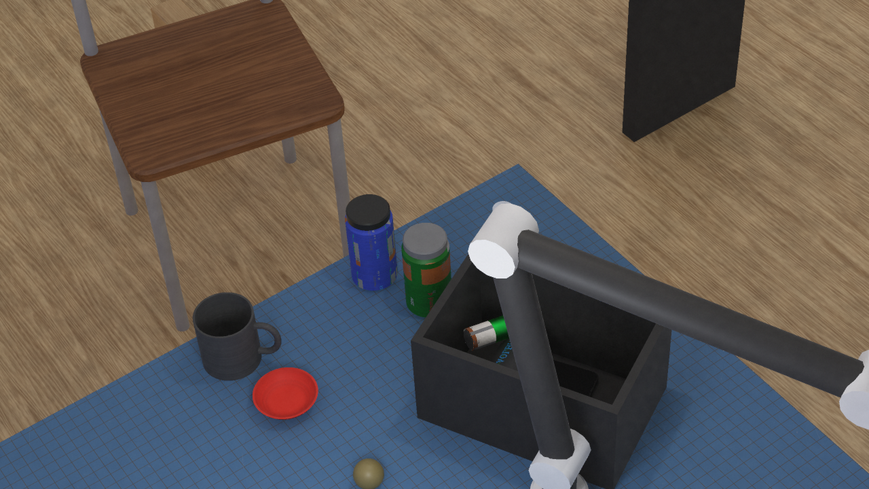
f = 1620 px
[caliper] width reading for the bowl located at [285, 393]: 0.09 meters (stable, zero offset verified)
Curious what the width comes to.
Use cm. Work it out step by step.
Actual span ≈ 9.0 cm (your figure)
Answer: 9.0 cm
